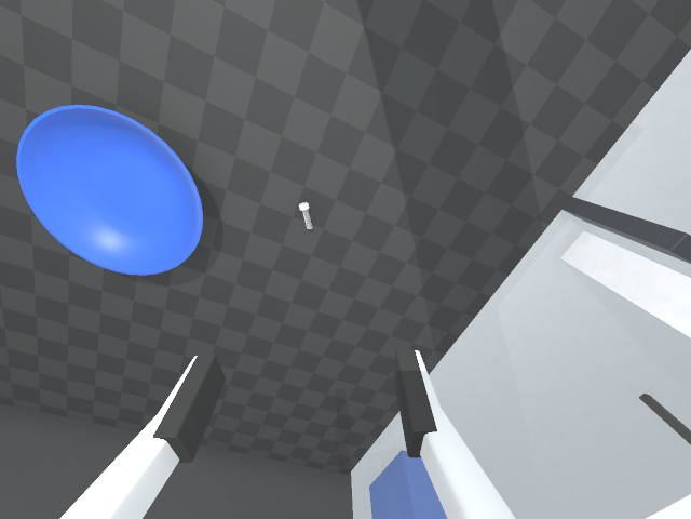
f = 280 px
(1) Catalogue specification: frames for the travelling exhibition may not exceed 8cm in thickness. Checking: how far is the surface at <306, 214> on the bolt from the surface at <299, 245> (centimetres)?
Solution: ~5 cm
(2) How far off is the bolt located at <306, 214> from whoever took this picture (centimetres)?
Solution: ~35.6 cm
